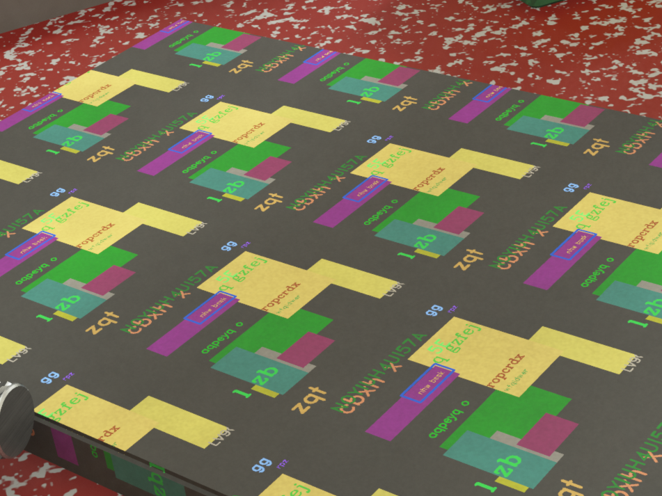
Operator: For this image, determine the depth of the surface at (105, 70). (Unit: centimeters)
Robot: 41.8 cm
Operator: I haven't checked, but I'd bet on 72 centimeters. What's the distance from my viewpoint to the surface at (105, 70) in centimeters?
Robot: 41.8 cm
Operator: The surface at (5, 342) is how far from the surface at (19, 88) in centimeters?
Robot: 14.8 cm
